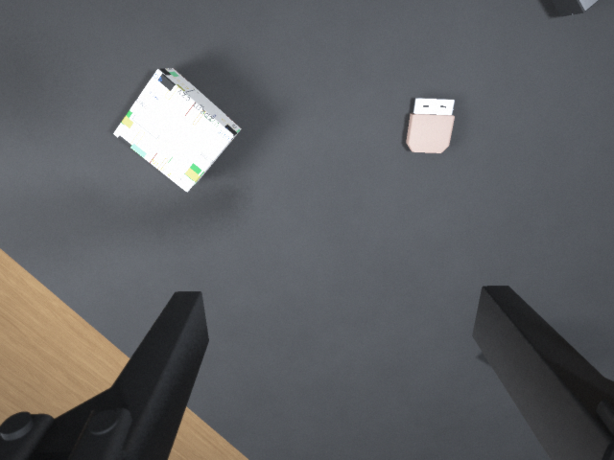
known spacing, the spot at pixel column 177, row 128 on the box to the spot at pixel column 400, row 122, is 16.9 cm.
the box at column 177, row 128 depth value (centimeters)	26.9
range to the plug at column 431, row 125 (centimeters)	28.3
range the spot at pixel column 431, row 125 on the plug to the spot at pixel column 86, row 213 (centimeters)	30.2
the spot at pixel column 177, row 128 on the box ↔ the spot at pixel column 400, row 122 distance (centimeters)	16.9
